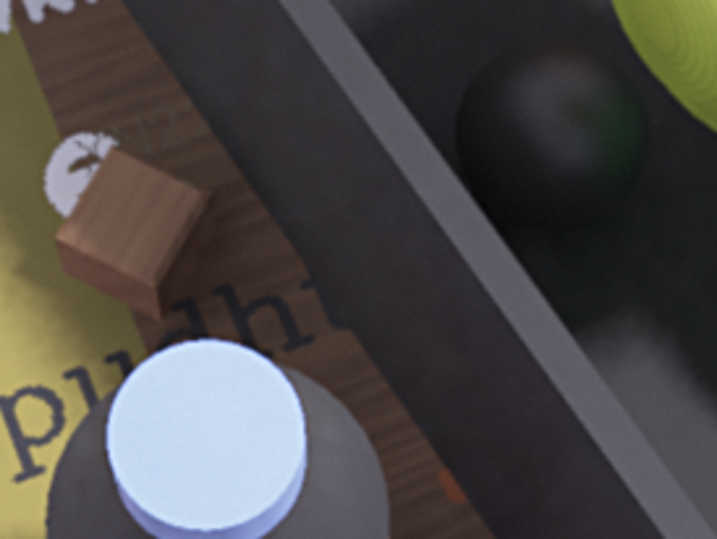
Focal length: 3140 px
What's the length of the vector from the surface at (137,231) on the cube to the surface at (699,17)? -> 150 mm
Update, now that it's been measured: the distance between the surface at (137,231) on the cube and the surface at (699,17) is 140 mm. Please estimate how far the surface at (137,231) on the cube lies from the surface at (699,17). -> 140 mm
